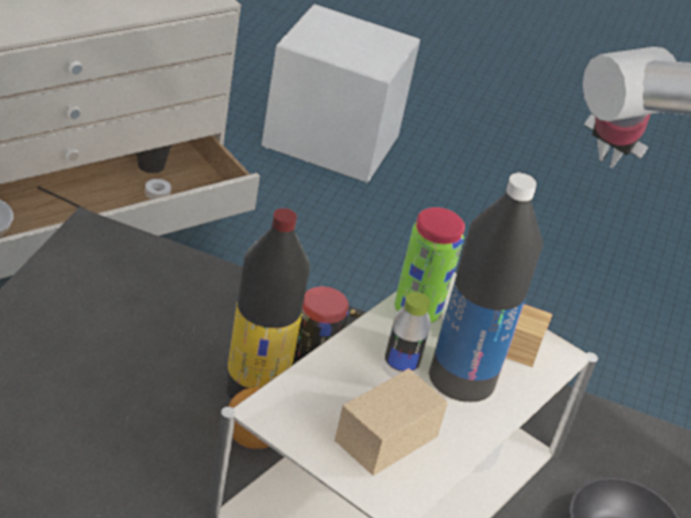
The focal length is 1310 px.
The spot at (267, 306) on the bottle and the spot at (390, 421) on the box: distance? 1 foot
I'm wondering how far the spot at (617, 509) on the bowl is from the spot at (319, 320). 1.6 feet
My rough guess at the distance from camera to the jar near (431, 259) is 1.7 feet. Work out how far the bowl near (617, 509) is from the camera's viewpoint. 5.8 feet
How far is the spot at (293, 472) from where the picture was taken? 5.7 feet
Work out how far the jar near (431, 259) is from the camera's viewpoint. 5.4 feet
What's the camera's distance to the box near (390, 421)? 4.9 feet
